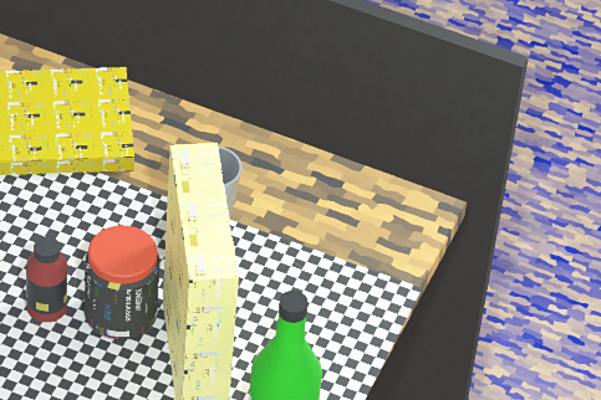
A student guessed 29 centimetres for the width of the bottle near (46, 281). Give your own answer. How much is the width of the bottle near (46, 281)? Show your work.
Distance: about 320.0 cm
Opposite edges: (26, 279), (66, 279)
Size in the image = 66 - 26 = 40 px
Focal length: about 2790 px
Real size = distance * size in the image / focal length = 320.0 * 40 / 2790 = 4.6 cm
